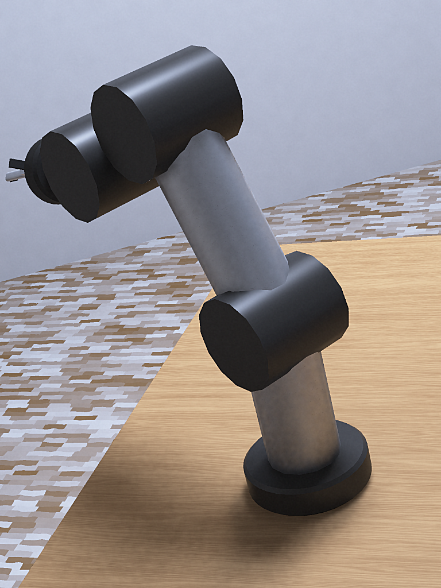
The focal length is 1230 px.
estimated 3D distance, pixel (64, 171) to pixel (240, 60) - 2.91 m.
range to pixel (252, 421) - 1.46 m.
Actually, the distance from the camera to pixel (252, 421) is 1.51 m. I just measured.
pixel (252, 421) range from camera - 1.51 m.
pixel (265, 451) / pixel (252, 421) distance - 0.13 m.
